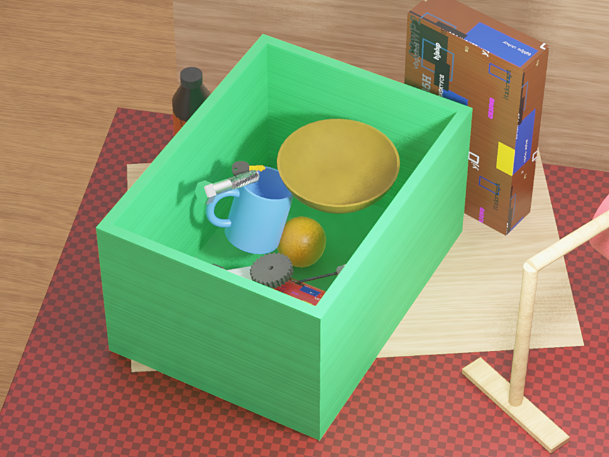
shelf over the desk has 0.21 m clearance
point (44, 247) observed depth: 3.64 m
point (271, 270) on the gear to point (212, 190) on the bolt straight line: 0.13 m
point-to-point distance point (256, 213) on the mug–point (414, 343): 0.26 m
